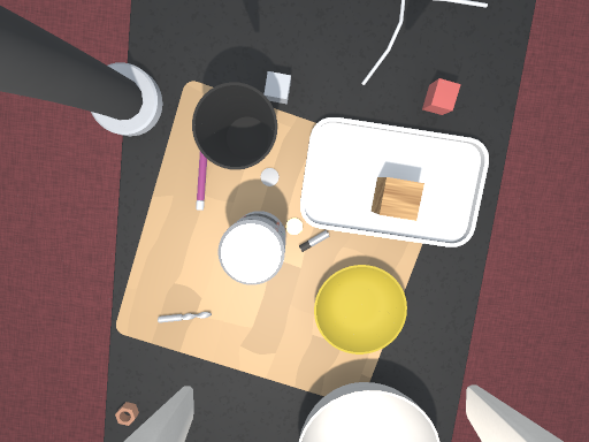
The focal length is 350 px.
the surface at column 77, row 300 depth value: 140.8 cm
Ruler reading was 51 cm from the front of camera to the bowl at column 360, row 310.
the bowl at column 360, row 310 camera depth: 51 cm
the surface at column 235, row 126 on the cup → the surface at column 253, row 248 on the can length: 18.5 cm
